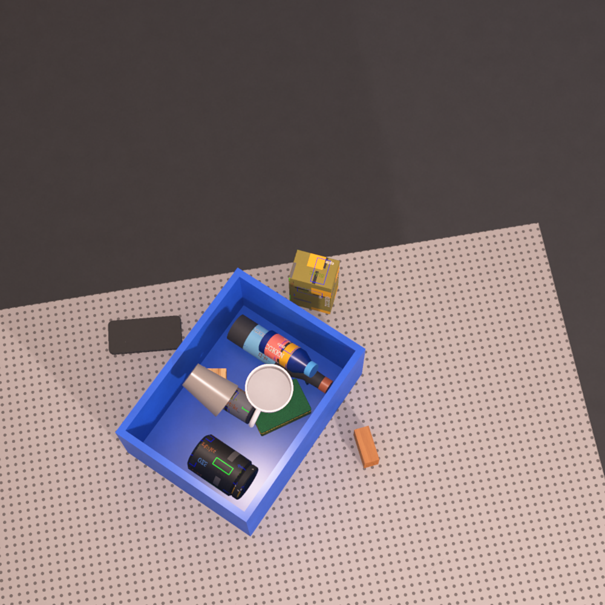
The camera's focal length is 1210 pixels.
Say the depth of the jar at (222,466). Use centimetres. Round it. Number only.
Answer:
233
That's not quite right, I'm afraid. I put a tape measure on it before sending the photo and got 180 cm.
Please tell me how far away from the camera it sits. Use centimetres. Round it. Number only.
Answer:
180
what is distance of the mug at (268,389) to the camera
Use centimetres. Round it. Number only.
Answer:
183
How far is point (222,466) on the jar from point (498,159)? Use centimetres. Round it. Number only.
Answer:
111
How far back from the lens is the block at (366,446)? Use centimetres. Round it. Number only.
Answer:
184
